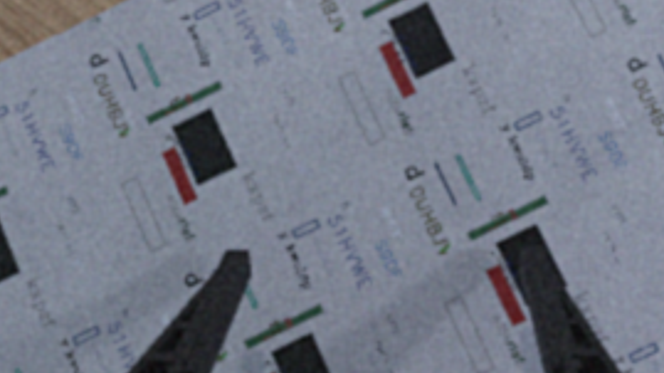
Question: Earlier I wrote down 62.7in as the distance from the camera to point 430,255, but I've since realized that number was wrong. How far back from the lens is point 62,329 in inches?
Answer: 7.4in.

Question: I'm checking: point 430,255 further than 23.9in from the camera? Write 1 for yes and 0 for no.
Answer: 0

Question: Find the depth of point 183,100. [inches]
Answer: 6.9in.

